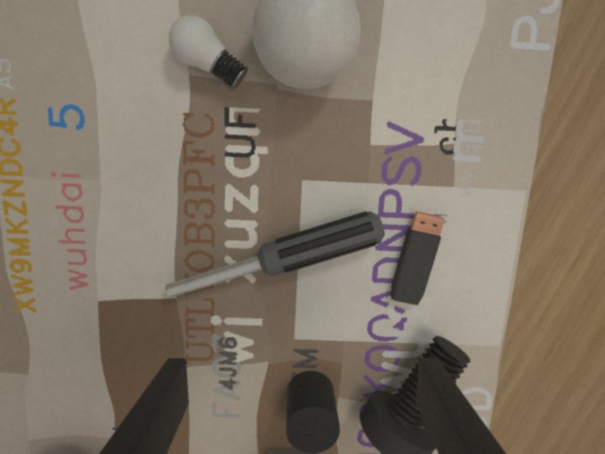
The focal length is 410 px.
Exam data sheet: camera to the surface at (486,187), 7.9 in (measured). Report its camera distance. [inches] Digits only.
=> 7.9
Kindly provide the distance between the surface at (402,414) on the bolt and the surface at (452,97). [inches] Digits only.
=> 5.9
